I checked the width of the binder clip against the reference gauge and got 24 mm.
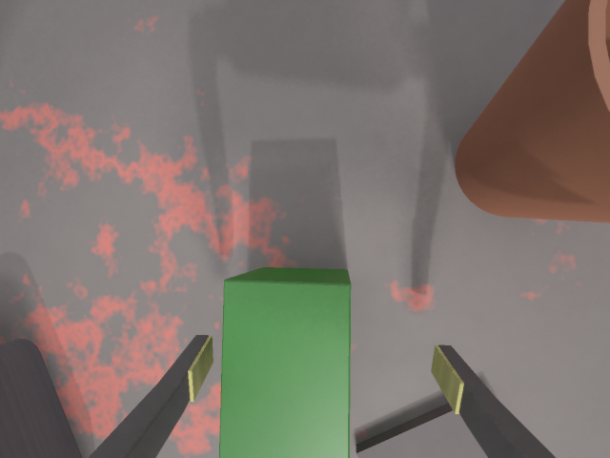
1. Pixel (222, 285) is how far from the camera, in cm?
Pixel (222, 285) sits about 16.6 cm away.
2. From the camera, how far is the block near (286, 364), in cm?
I'd estimate 10.3 cm.
